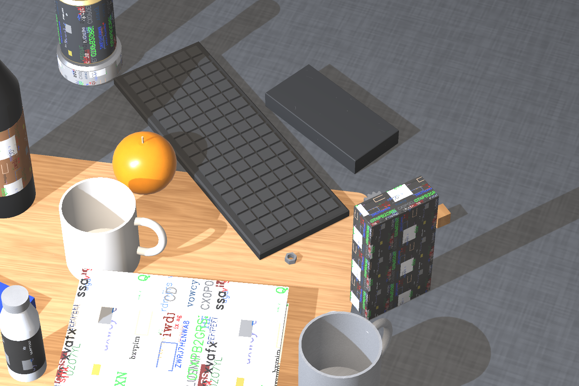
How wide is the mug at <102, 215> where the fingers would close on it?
about 0.11 m
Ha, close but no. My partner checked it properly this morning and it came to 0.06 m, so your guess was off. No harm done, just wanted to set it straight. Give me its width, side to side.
0.06 m
